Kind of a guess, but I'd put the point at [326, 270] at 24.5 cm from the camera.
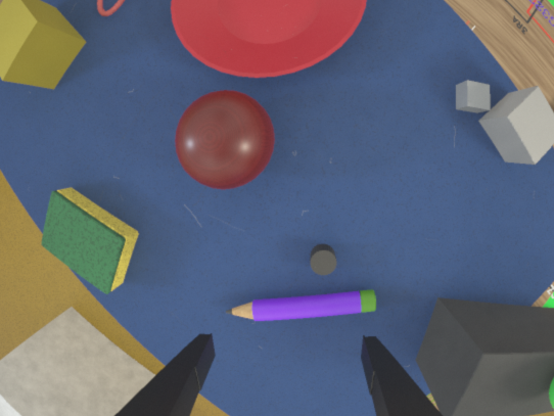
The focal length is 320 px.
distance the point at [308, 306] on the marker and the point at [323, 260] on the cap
It's about 4.1 cm.
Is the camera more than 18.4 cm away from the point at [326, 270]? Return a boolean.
True
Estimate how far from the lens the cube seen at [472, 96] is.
Looks like 19.4 cm.
